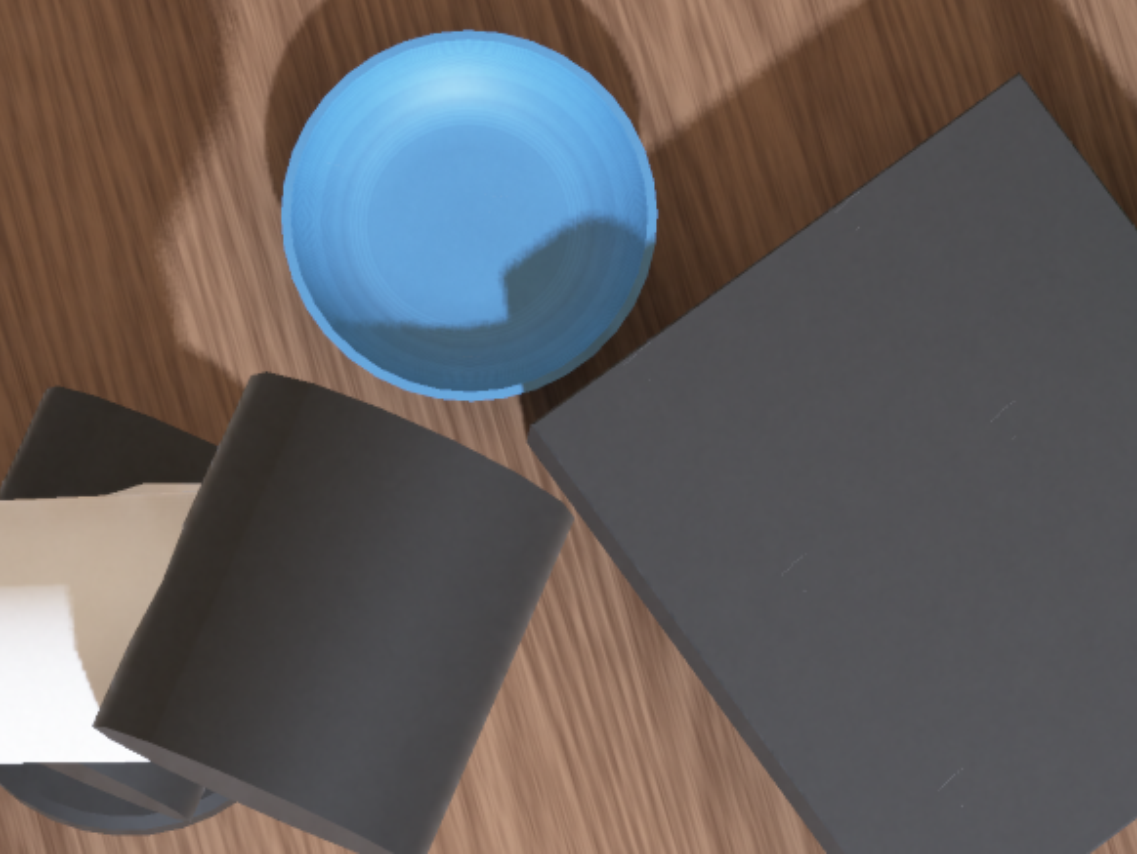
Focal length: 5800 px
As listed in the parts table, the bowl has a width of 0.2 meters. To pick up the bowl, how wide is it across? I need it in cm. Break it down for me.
Real size: about 20.0 cm, as given
So the width is 20.0 cm.
